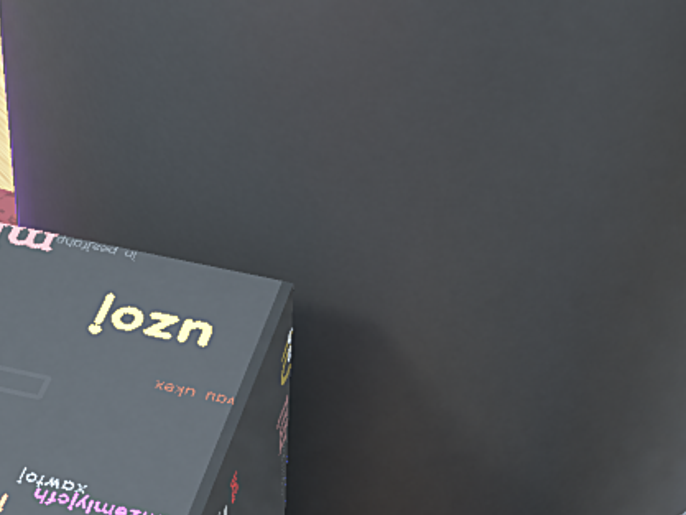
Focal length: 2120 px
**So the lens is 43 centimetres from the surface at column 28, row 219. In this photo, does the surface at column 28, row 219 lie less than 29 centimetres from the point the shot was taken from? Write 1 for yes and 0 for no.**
0

